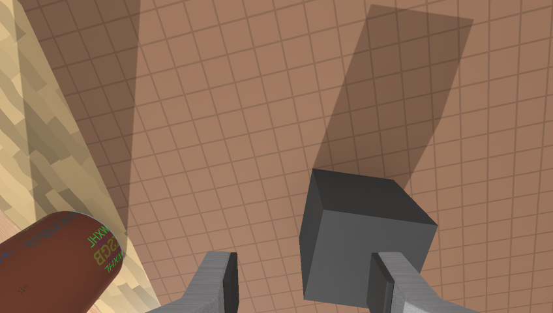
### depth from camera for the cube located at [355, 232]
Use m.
0.126 metres

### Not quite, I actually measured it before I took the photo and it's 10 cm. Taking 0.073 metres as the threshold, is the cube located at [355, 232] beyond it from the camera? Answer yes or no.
yes

